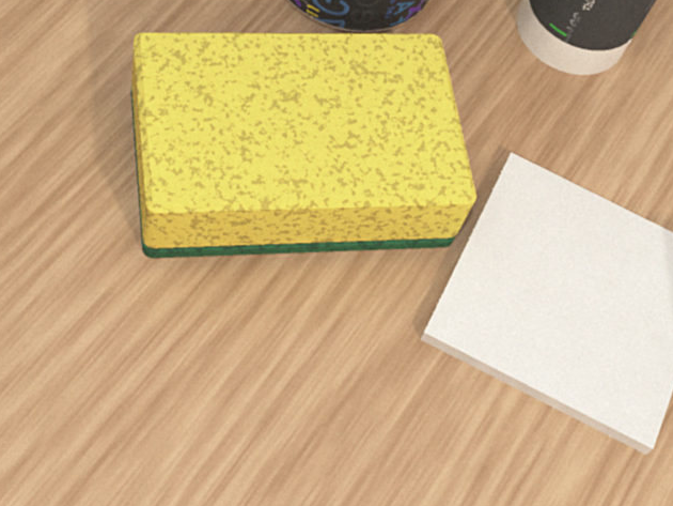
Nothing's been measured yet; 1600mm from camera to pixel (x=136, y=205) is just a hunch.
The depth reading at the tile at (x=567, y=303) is 406mm.
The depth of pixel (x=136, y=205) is 400mm.
